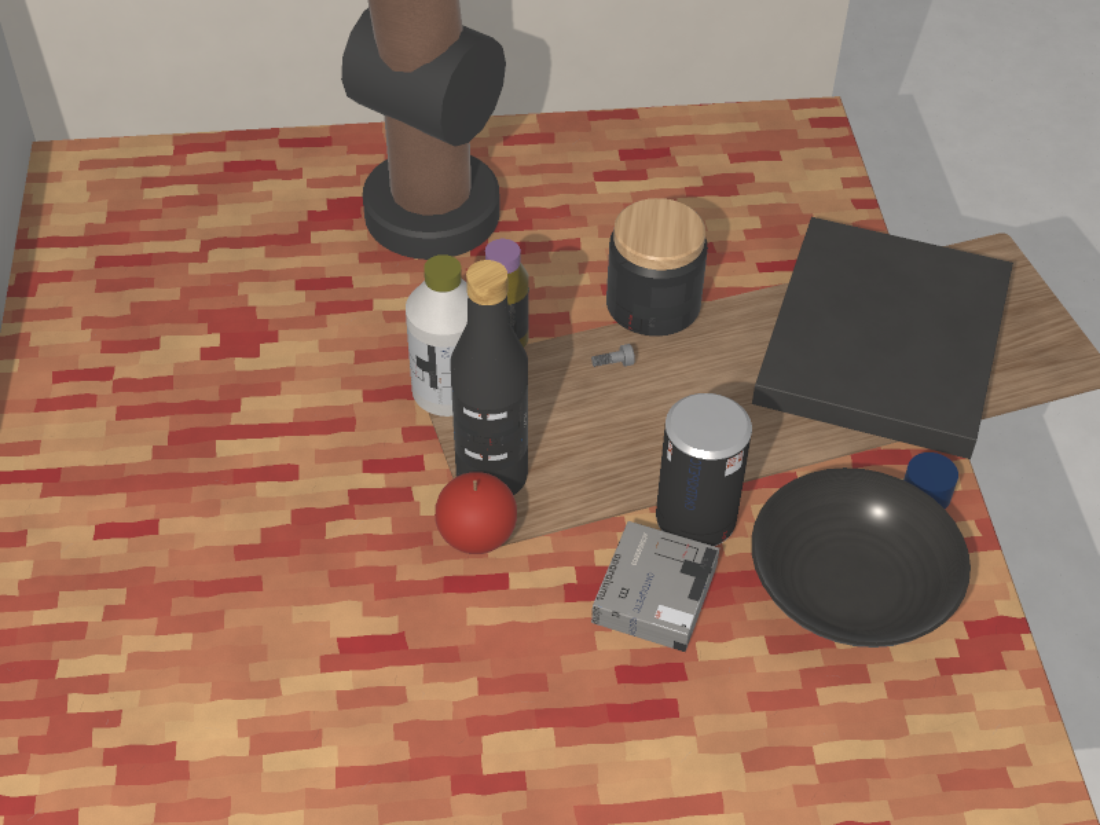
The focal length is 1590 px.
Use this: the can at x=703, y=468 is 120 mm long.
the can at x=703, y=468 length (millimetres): 120
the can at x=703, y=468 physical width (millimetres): 64
